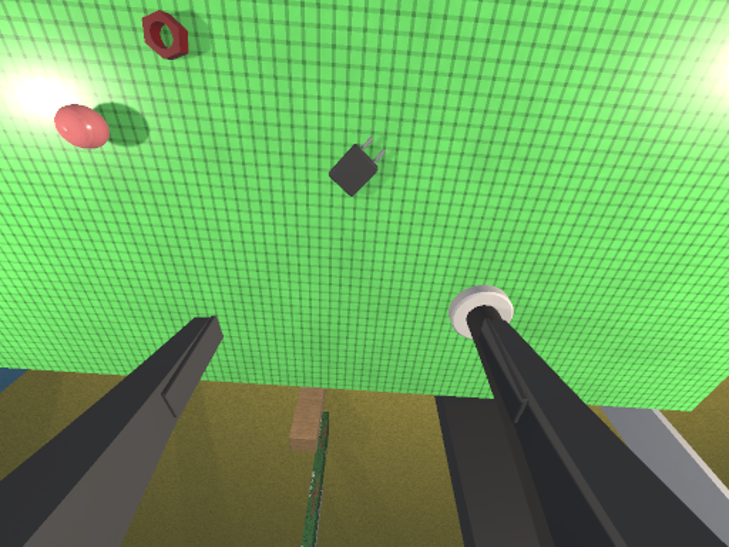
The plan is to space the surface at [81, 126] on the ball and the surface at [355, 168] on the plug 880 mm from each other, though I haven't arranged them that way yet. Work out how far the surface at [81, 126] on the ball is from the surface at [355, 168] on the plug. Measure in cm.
Roughly 27.7 centimeters
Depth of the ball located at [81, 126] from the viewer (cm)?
Roughly 30.8 centimeters
